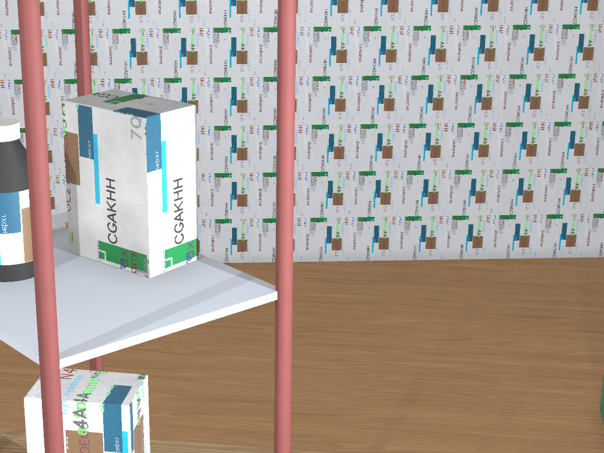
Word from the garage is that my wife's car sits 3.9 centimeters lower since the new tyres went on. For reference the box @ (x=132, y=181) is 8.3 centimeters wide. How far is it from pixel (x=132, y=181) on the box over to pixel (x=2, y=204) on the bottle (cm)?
7.7
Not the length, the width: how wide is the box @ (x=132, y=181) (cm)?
8.3
